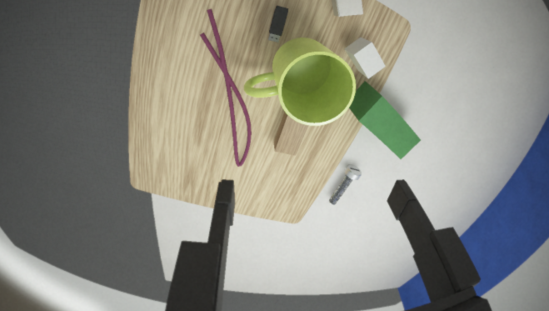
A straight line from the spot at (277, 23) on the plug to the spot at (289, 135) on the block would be 15 cm long.
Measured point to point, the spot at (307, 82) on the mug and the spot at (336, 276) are 65 cm apart.
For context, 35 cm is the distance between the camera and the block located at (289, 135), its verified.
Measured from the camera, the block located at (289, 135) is 35 cm away.
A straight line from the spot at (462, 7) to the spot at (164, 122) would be 53 cm long.
